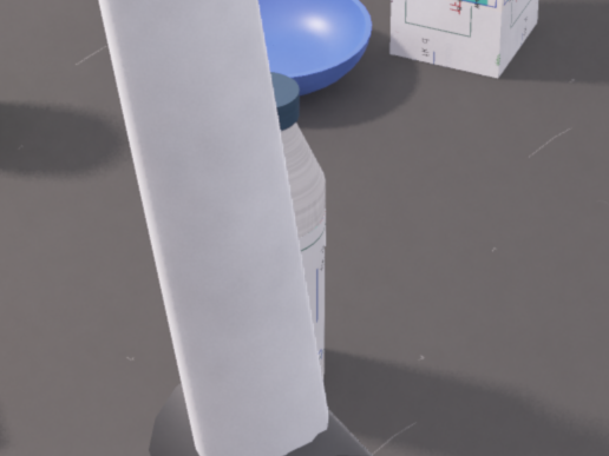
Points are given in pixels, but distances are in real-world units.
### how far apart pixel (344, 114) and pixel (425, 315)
18 cm

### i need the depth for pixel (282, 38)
145.4 cm

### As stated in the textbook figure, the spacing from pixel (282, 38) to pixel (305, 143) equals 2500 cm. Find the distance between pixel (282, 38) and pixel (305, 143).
I think there's been a mix-up: it looks like 32 cm, not 2500 cm.

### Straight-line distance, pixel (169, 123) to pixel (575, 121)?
65.8 cm

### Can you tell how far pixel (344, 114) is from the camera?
139.8 cm

